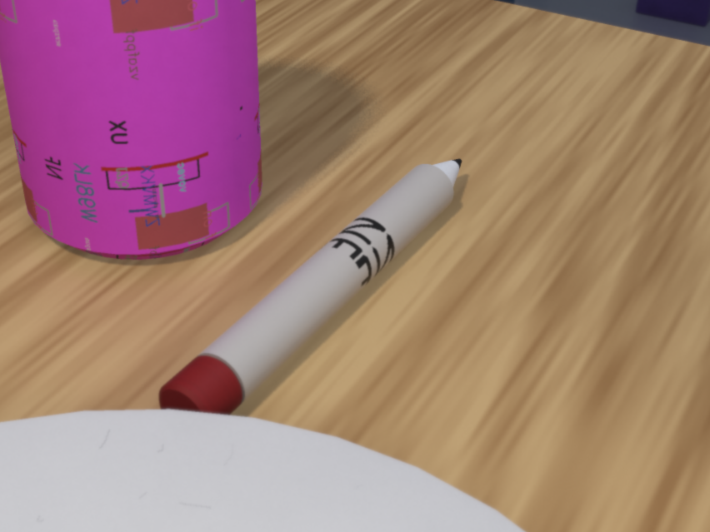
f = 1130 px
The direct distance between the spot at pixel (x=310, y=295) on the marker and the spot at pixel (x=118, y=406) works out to 2.1 in.
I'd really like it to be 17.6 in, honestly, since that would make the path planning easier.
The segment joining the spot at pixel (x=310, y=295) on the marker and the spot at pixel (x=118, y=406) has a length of 2.1 in.
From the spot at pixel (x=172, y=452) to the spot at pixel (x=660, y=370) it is 4.9 in.
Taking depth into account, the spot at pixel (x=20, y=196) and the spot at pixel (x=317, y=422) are 5.3 in apart.
